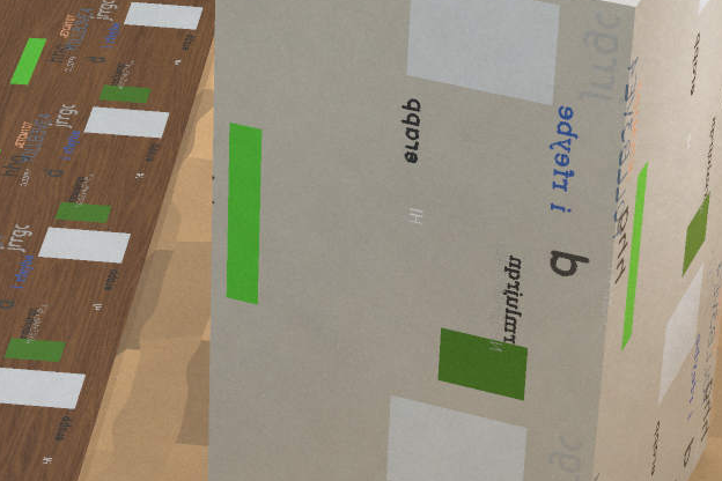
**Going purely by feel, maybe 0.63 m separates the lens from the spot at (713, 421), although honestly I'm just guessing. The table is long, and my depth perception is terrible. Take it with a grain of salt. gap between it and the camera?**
0.554 m

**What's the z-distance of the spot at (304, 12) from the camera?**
0.441 m

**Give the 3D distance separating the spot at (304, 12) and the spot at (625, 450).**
0.091 m

